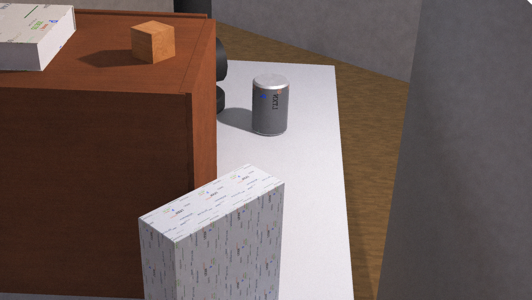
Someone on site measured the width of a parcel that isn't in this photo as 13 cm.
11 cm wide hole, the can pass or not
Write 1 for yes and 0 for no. 1
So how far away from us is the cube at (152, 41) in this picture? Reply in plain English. The camera is separated from the cube at (152, 41) by 77 cm.
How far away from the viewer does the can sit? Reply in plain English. The depth of the can is 125 cm.
